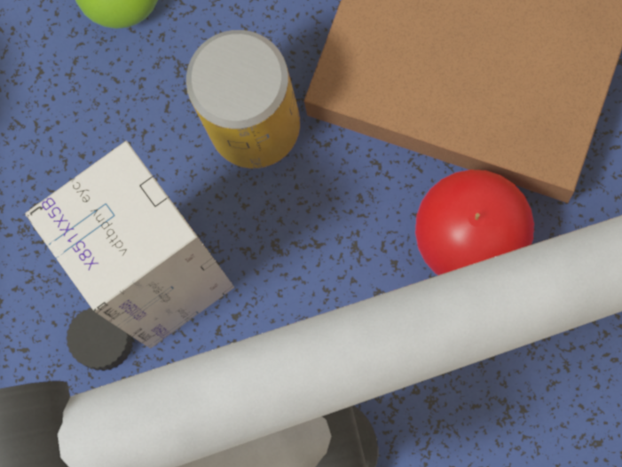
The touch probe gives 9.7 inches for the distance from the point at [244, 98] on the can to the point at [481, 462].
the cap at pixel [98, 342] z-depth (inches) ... 34
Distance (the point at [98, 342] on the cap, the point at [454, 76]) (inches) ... 9.9
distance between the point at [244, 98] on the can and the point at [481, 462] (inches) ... 9.7
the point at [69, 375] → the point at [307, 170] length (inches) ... 7.2
